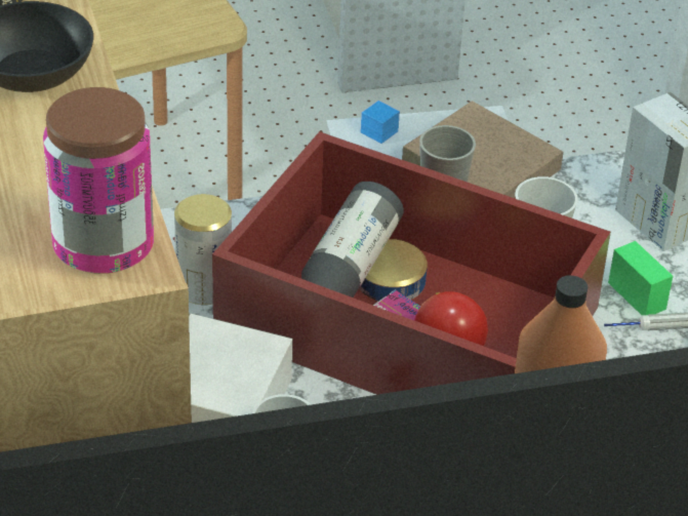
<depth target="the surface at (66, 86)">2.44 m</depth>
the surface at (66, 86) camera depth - 2.44 m
